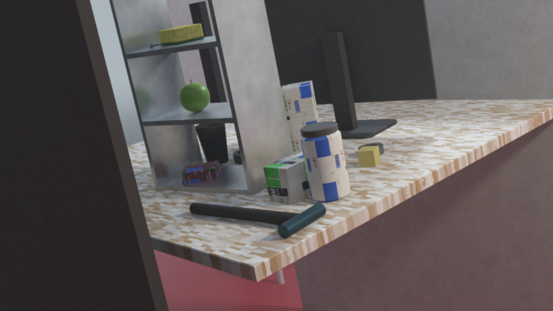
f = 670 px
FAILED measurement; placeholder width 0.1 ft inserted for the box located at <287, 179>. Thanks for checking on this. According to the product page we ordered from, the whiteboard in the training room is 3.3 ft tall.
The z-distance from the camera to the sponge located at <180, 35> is 5.1 ft.
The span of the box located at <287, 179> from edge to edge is 0.3 ft.
